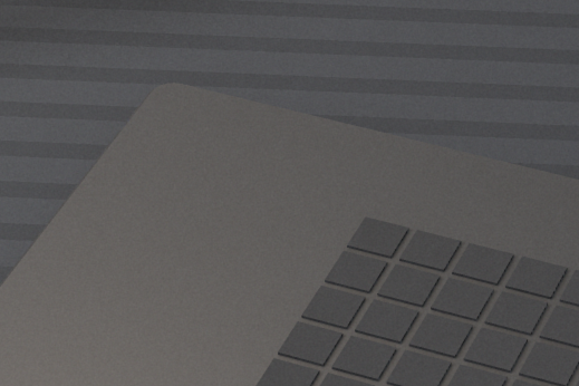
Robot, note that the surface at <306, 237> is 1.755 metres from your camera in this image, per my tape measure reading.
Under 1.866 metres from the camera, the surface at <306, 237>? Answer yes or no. Yes.
